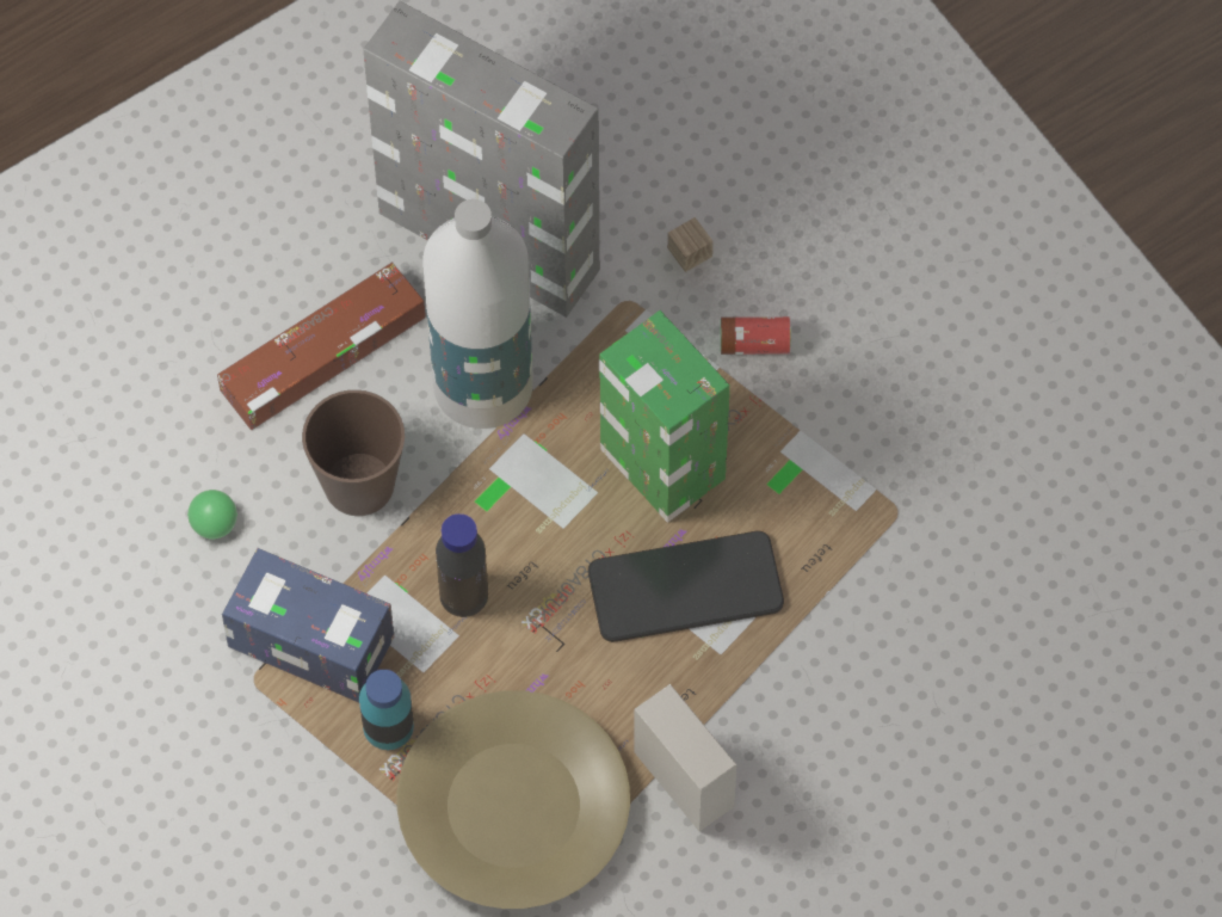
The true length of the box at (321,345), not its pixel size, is 19 centimetres.
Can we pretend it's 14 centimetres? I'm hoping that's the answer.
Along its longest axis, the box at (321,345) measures 19 centimetres.
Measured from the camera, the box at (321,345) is 407 centimetres away.
